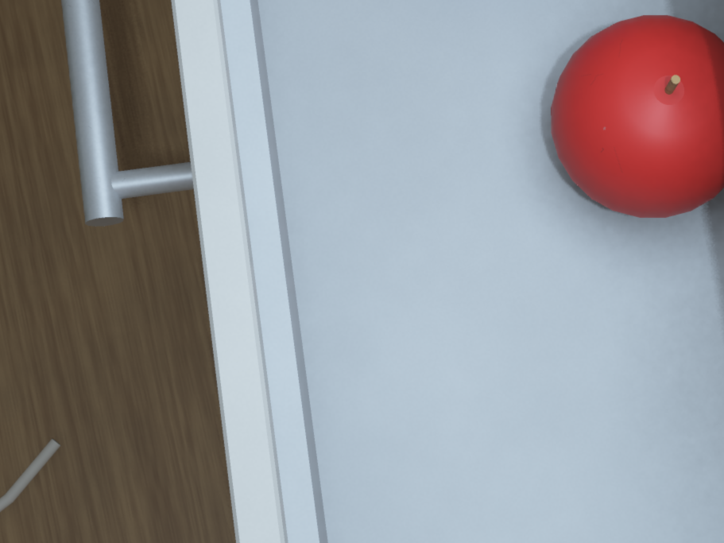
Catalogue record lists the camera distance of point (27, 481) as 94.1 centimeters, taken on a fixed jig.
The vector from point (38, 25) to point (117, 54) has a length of 5.4 centimeters.
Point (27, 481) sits 94.1 centimeters from the camera.
